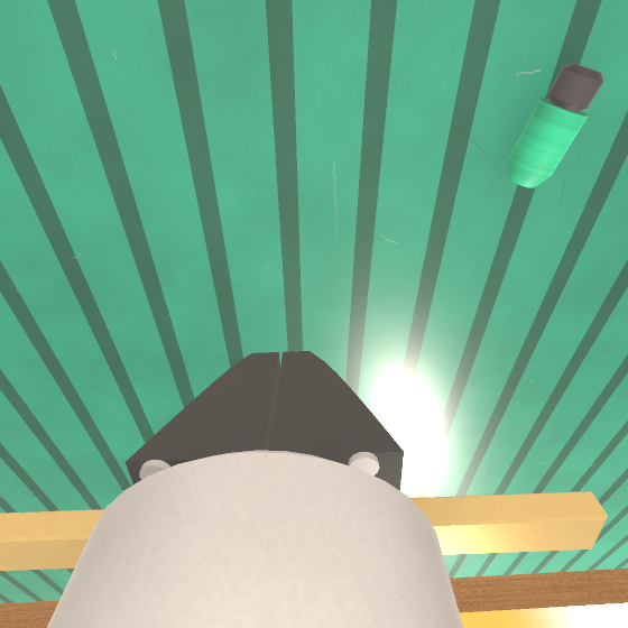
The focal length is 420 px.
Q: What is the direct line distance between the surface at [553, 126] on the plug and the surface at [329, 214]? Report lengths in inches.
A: 3.8 inches
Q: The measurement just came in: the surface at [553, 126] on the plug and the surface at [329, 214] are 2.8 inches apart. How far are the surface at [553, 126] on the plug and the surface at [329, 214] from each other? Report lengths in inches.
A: 2.8 inches
